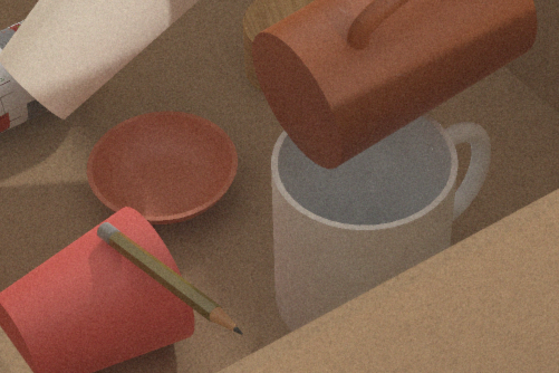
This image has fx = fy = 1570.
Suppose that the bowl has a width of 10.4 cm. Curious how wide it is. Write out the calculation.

Actual span ≈ 10.4 cm (given)
So the width is 10.4 cm.
